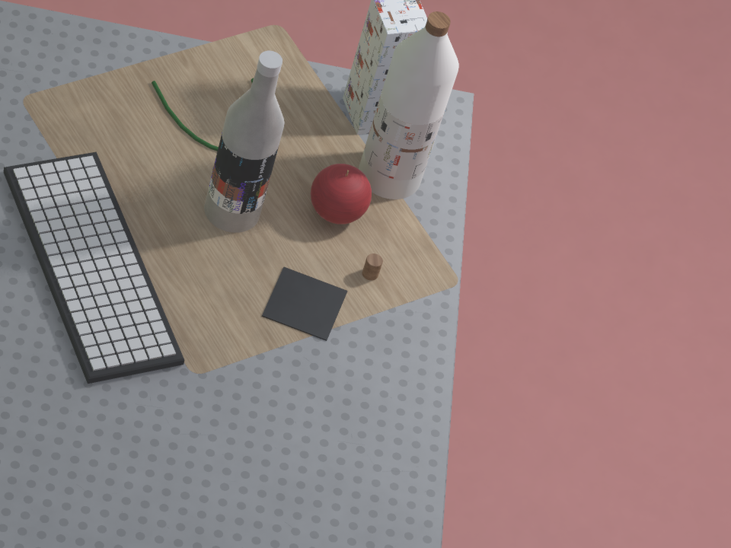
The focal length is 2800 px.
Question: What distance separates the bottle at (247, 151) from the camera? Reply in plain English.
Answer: The distance between the lens and the bottle at (247, 151) is 11.9 ft.

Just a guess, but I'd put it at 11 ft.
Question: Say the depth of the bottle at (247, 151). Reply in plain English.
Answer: The bottle at (247, 151) is at a depth of 11.9 ft.

